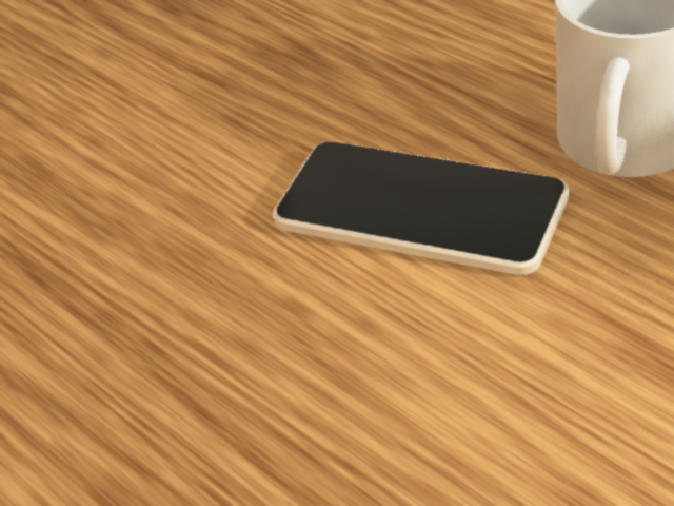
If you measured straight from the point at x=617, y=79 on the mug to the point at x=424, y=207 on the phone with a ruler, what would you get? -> roughly 117 mm
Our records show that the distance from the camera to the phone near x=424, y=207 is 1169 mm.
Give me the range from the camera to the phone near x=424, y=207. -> 1169 mm
